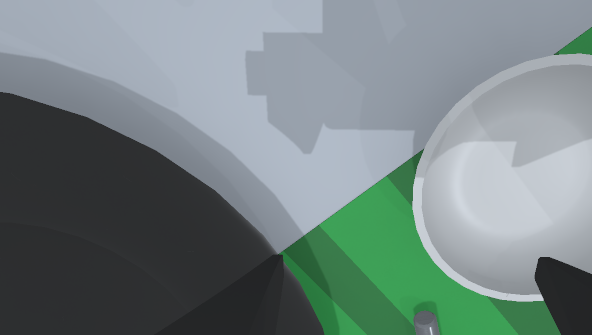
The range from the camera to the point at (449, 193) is 0.13 meters.
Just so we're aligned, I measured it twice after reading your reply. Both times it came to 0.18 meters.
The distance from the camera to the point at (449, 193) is 0.18 meters.
